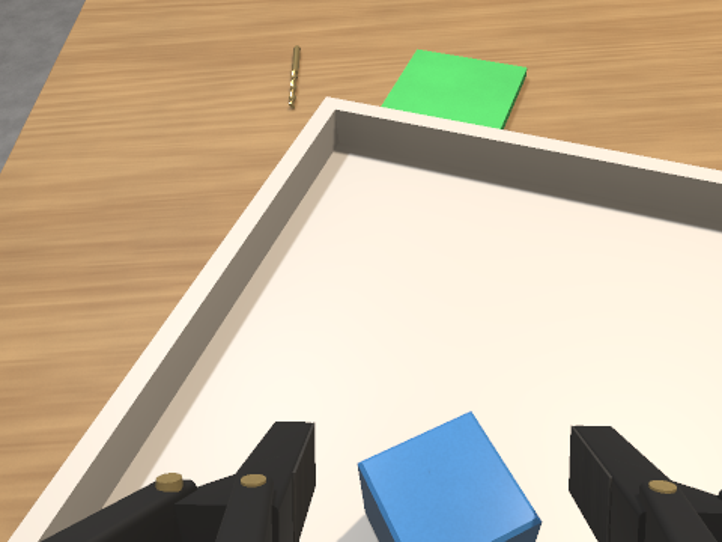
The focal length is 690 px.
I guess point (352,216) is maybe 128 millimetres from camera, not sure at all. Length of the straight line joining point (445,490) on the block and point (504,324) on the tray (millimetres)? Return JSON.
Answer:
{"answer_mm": 89}
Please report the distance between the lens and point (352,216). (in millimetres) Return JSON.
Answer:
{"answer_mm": 292}
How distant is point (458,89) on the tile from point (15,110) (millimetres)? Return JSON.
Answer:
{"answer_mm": 1721}
